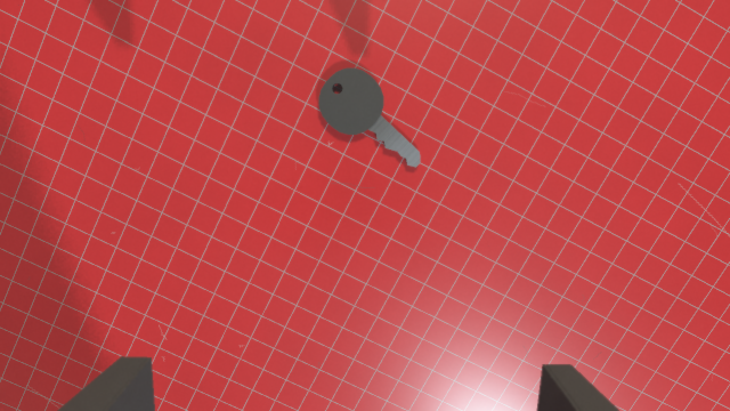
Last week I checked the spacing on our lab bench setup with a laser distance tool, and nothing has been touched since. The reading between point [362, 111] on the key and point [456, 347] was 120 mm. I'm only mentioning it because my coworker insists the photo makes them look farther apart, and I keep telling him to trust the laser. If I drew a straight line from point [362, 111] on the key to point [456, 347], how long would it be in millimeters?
I get 120 mm.
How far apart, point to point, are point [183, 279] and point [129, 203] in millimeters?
I get 41 mm.
